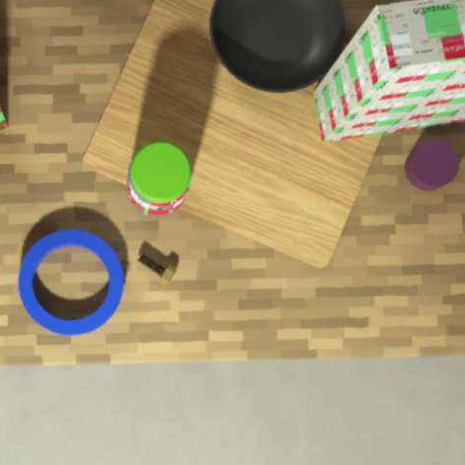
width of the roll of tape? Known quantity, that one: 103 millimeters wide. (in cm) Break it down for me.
Real size = 10.3 cm (your figure)
There's nothing to calculate: the width is 10.3 cm.
